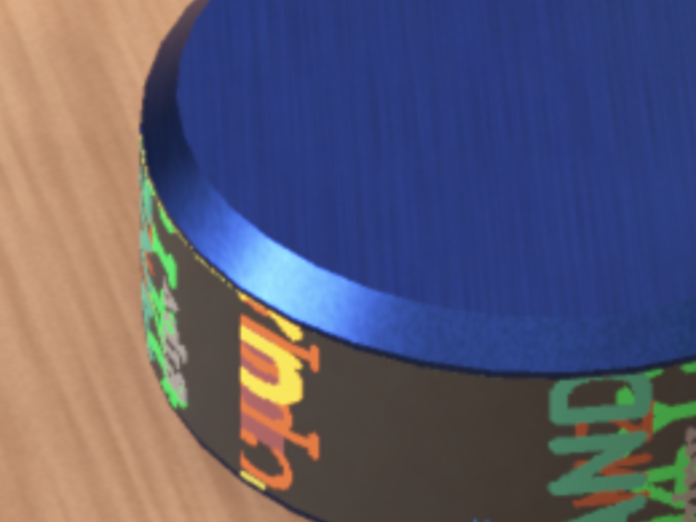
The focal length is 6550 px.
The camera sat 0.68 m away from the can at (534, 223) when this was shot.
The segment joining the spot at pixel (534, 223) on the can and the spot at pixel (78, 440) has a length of 0.06 m.
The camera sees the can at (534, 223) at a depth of 0.68 m.
